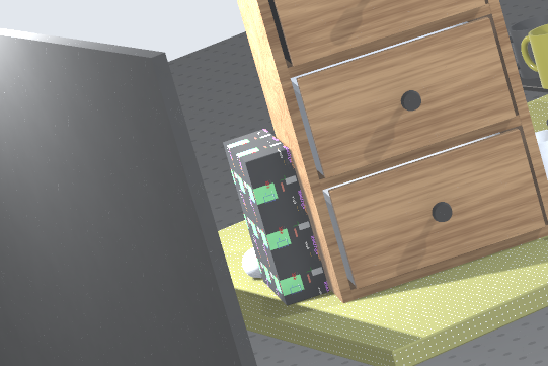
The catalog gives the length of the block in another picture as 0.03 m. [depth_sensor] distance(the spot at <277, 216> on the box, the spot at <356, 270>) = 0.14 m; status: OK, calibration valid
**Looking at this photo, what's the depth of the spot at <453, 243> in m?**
Approximately 5.13 meters.

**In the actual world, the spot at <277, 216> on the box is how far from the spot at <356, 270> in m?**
0.14 meters.

